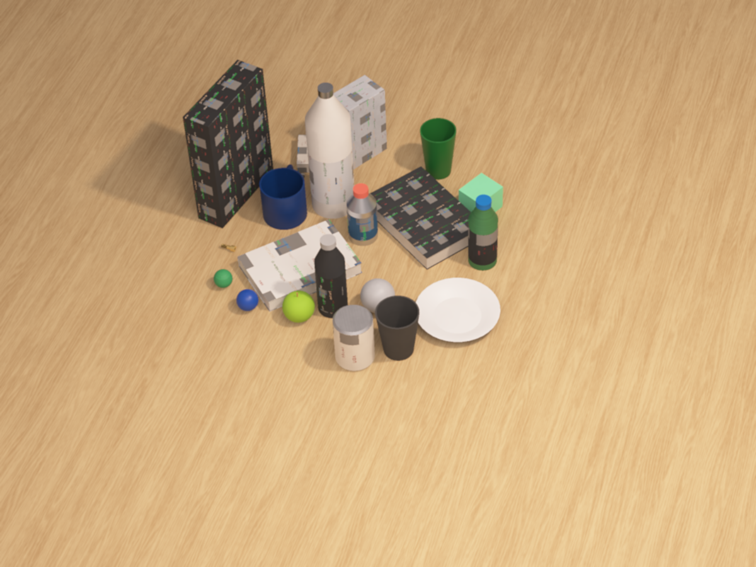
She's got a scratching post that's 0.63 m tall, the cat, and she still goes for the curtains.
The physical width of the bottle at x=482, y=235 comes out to 0.06 m.
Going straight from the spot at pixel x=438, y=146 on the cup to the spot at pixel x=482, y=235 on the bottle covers 0.26 m.
